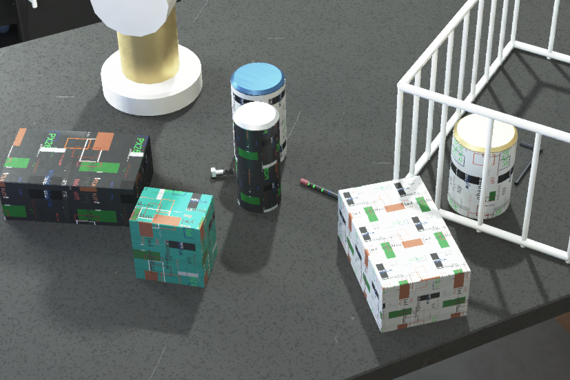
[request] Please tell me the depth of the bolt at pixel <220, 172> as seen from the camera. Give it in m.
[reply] 1.59 m
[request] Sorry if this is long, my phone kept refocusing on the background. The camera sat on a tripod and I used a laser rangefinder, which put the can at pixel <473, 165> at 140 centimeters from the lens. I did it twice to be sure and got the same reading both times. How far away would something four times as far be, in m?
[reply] 5.6 m
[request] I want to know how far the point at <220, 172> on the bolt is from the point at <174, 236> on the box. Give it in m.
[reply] 0.19 m
